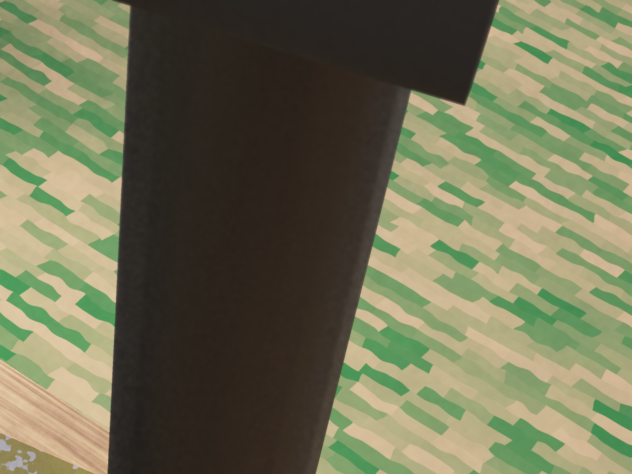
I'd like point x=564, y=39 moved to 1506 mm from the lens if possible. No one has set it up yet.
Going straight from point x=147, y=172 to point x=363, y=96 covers 45 mm.
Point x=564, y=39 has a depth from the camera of 2542 mm.
